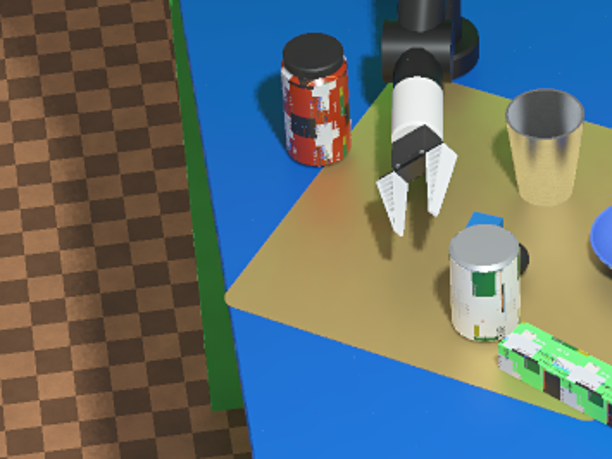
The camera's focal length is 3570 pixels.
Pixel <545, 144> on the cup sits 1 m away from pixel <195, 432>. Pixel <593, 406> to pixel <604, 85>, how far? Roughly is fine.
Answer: ~0.5 m.
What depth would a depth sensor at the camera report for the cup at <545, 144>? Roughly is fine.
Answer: ~3.7 m.
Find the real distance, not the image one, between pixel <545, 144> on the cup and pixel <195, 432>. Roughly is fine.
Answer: 1 m.
